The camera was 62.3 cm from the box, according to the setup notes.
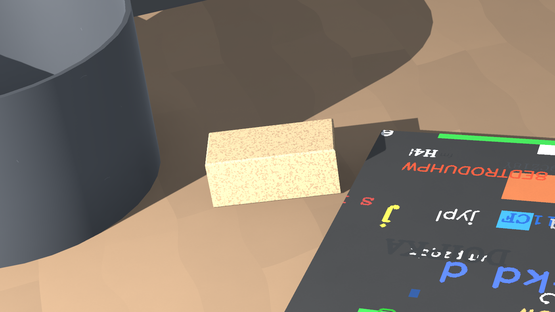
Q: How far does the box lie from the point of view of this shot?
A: You said it's 62.3 cm.
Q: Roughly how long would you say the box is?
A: 7.1 cm end to end.
